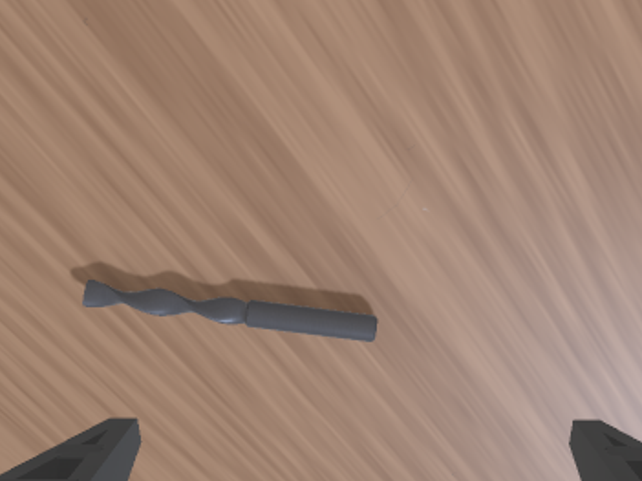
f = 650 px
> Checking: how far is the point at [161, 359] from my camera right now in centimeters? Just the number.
20.6
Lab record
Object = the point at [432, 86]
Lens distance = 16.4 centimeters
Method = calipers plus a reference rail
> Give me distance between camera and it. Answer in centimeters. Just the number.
16.4
